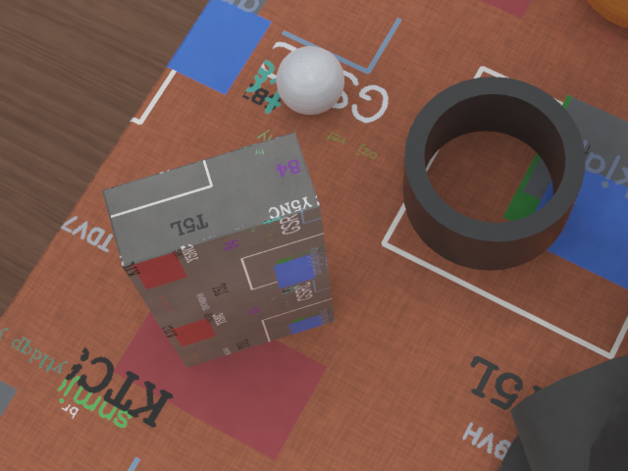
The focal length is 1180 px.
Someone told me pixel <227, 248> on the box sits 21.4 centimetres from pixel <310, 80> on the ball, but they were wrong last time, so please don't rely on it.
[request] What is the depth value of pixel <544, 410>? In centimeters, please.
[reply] 50.8 centimetres
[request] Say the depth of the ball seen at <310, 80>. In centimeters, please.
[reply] 67.3 centimetres
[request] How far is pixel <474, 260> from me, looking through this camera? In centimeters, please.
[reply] 65.5 centimetres
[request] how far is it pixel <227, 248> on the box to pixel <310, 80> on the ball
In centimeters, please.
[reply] 19.1 centimetres
